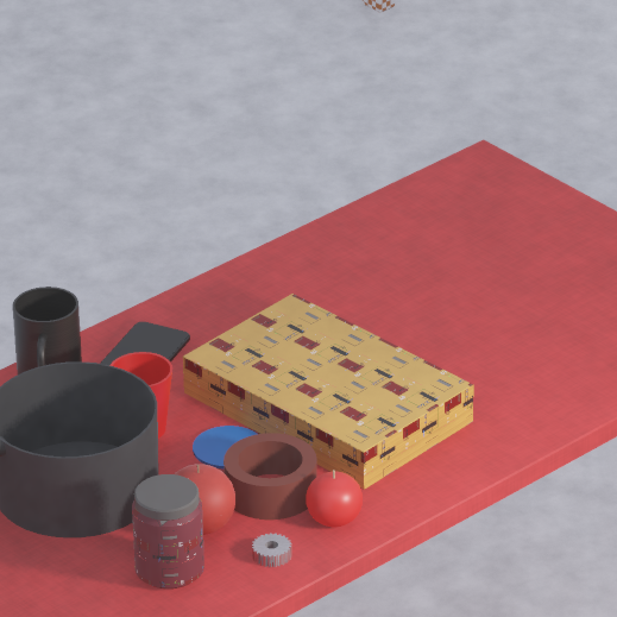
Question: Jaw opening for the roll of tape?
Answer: 0.1 m

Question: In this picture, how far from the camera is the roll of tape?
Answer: 4.64 m

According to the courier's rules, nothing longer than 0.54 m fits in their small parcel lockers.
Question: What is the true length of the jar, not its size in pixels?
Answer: 0.13 m

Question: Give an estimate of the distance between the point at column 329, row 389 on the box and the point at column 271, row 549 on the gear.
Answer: 0.28 m

